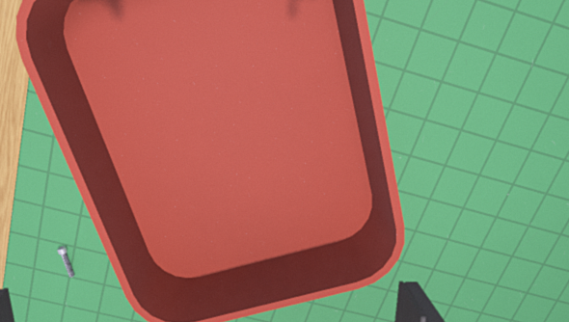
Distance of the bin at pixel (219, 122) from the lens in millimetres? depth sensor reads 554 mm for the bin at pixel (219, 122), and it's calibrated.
554 mm
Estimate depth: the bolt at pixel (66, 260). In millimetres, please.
approx. 586 mm
